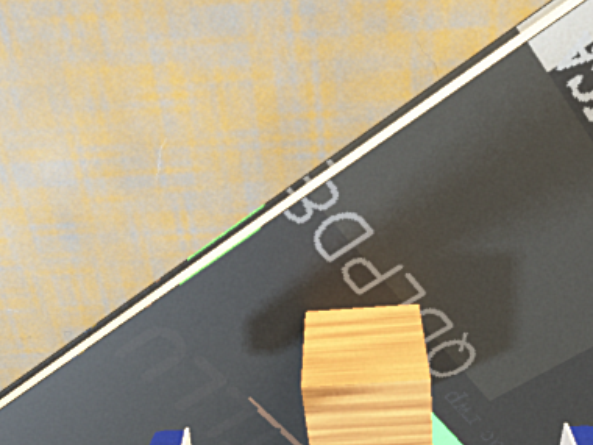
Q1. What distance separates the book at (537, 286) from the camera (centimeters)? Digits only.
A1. 15.3

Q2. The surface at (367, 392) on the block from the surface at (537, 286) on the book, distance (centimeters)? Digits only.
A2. 4.3

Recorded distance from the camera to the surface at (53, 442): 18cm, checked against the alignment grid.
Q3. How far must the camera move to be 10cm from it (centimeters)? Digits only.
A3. 8

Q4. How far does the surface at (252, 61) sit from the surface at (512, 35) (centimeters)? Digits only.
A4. 4.8

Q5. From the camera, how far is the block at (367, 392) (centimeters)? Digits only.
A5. 13.8

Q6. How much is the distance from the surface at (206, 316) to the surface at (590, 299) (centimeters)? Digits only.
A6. 7.9

